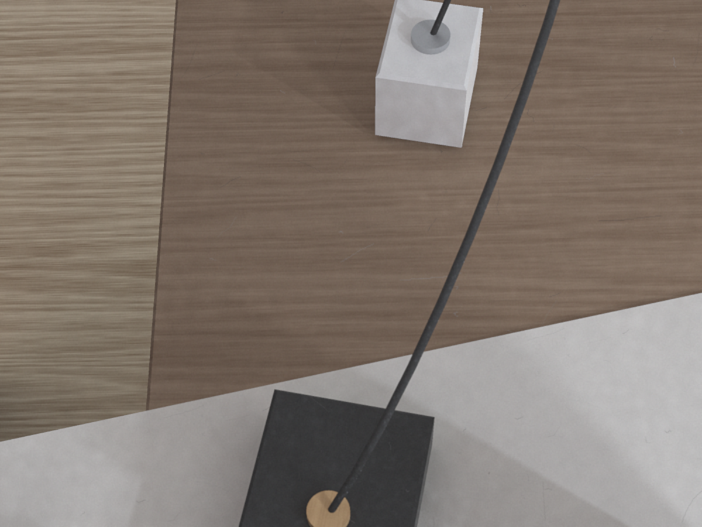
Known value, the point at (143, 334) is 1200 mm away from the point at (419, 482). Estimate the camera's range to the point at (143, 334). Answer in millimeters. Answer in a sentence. That's 1881 mm.
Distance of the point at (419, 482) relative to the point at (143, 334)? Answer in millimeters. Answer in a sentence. It's 1200 mm, as stated.
